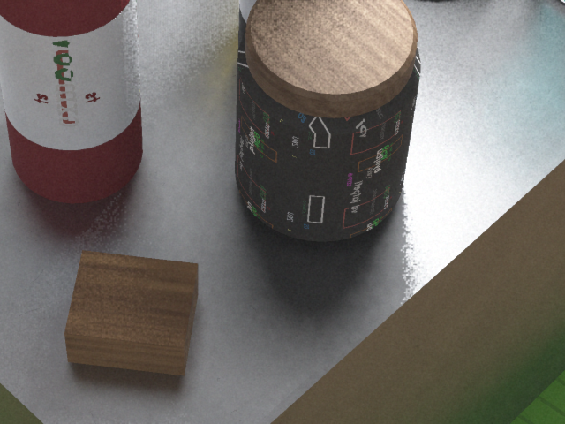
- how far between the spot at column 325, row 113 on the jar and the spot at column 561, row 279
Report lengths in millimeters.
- About 281 millimetres.
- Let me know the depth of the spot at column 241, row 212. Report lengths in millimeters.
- The depth is 818 millimetres.
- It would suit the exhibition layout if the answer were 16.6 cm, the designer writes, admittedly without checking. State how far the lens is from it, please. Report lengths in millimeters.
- It's roughly 818 millimetres from the lens.
